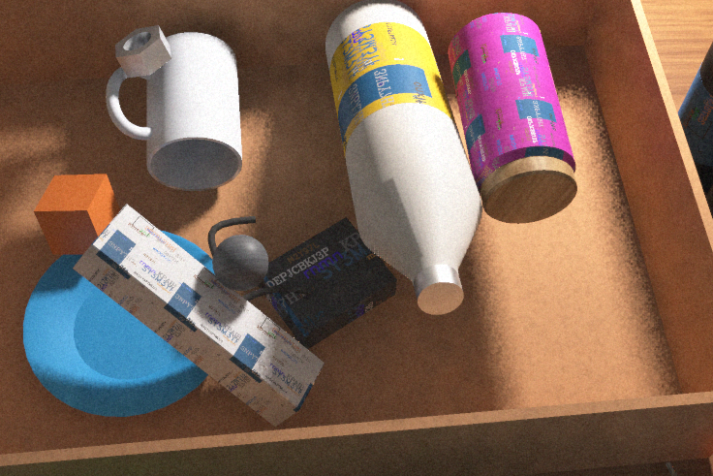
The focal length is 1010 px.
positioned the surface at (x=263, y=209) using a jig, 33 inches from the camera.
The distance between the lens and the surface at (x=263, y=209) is 33 inches.
